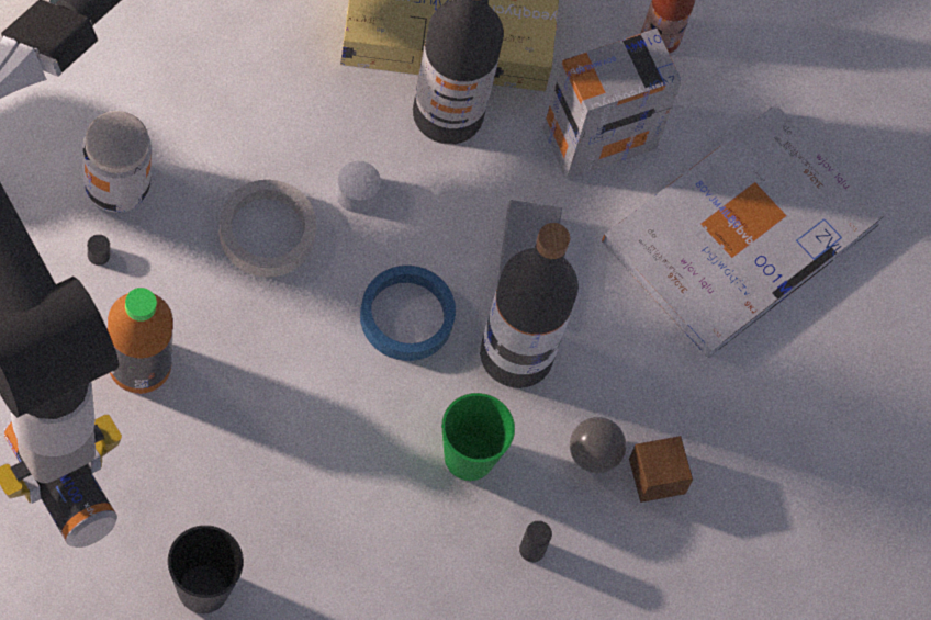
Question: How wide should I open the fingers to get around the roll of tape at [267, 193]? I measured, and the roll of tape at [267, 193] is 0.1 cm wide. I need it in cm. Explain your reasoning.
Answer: 0.1 cm can't be right, so I'll go by the picture.
Depth ~ 324.5 cm
Edge pixels: (220, 228), (315, 228)
Apparent size = 315 - 220 = 95 px
Focal length ~ 3160 px
Actual size = depth * apparent size / focal length = 324.5 * 95 / 3160 = 9.8 cm
